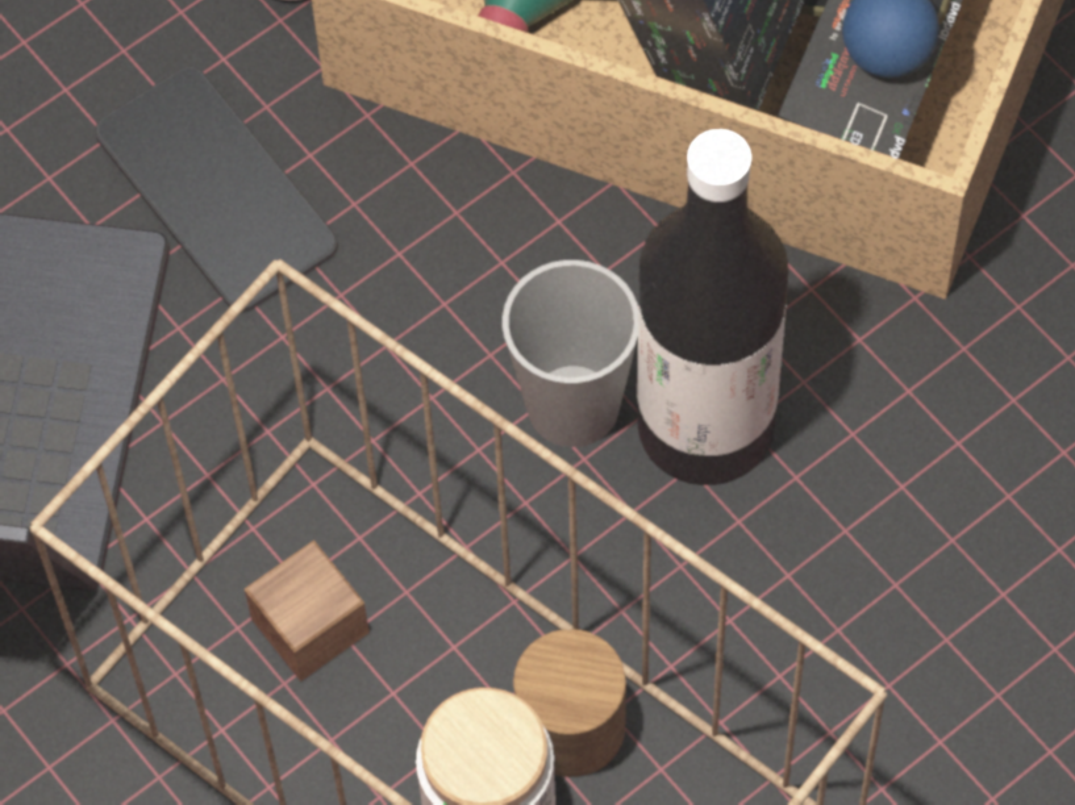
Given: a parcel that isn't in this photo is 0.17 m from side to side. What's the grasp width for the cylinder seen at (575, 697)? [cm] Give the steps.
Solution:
Depth ≈ 191.2 cm
Edges: (540, 718), (624, 676)
Apparent size = √((624 − 540)² + (718 − 676)²) = 94 px
Focal length ≈ 3730 px
Real size = depth × apparent size ÷ focal length = 191.2 × 94 ÷ 3730 = 4.8 cm
